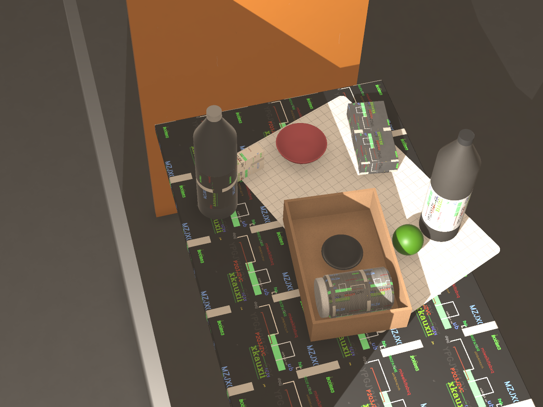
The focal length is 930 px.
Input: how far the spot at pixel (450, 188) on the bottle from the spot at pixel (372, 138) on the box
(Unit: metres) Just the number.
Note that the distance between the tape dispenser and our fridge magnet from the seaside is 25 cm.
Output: 0.32
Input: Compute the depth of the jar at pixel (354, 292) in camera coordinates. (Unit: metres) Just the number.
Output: 1.83
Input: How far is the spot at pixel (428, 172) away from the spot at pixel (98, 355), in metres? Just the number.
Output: 1.15
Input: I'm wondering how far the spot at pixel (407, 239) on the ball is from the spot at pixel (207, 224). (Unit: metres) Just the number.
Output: 0.43
